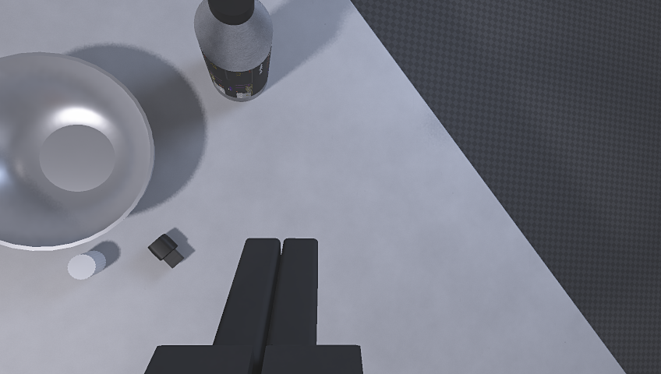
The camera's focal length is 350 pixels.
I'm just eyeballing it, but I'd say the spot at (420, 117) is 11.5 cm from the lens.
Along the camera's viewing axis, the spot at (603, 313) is 125.2 cm out.
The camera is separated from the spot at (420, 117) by 41.5 cm.
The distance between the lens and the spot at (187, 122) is 36 cm.
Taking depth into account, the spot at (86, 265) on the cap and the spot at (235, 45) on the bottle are 23.7 cm apart.
